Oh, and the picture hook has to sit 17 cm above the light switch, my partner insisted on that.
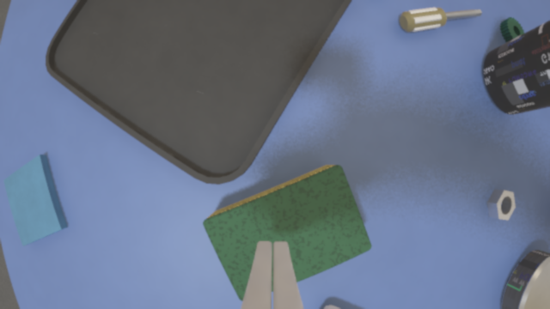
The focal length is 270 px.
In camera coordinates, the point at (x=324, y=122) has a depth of 19.3 cm.
